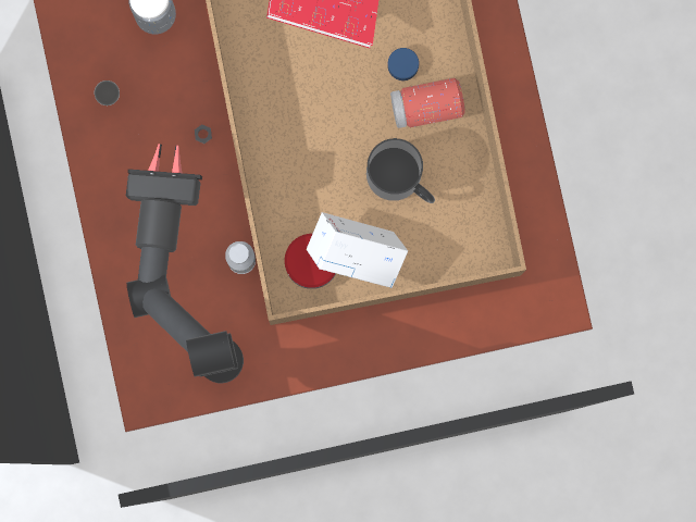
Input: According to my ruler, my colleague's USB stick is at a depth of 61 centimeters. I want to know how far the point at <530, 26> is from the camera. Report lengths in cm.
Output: roughly 494 centimeters
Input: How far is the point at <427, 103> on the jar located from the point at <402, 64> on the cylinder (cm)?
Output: roughly 9 centimeters
